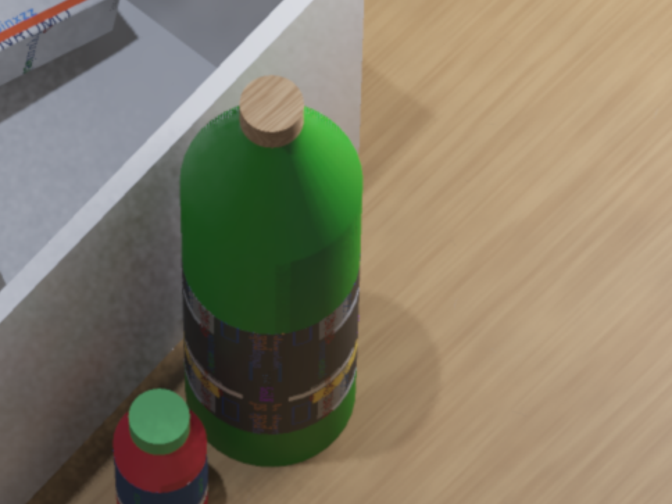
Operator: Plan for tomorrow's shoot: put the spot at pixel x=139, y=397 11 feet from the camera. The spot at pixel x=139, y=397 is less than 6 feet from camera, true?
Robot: no
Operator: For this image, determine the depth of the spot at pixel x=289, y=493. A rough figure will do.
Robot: 10 feet
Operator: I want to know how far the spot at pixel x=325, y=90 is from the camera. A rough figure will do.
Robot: 10 feet
